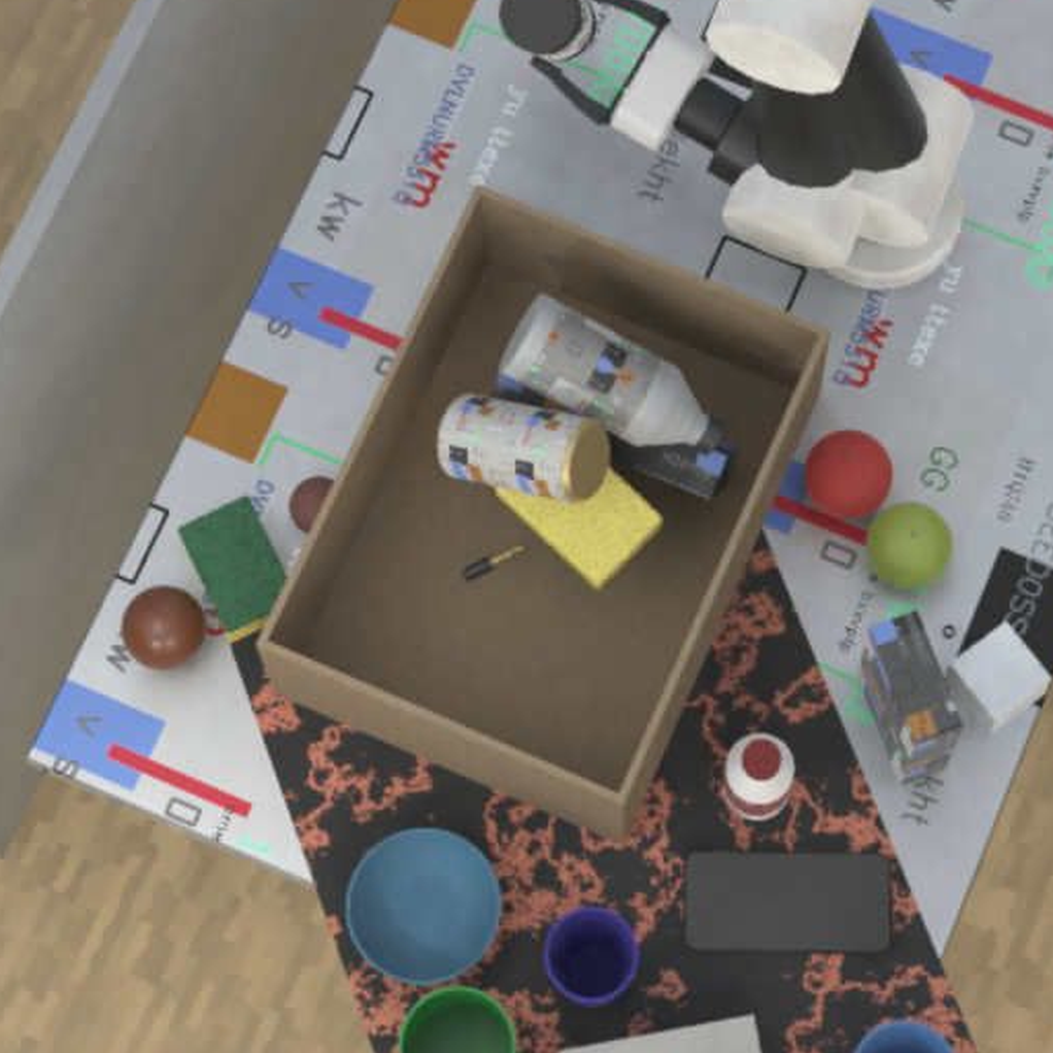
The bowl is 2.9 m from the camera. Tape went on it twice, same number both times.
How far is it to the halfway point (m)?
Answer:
1.45
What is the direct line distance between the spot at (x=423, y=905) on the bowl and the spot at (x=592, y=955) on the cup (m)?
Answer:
0.14
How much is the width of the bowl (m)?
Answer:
0.12
